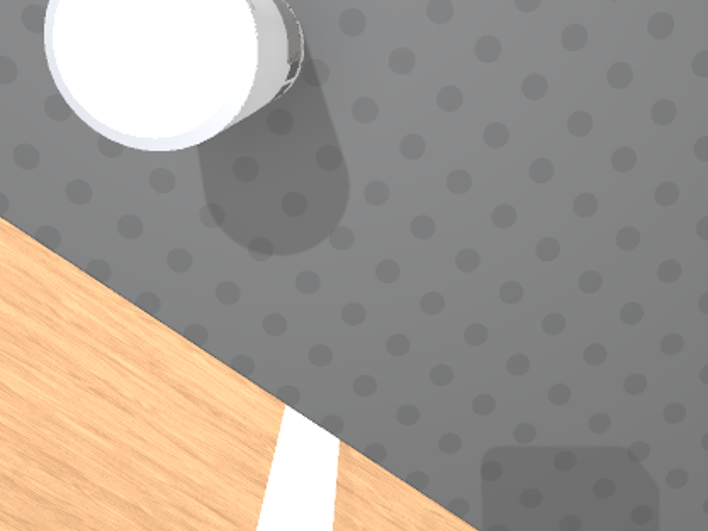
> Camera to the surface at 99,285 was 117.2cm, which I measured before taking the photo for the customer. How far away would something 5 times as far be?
586cm
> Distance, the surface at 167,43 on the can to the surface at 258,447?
About 116.3cm
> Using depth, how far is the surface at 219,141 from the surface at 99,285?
About 94.1cm
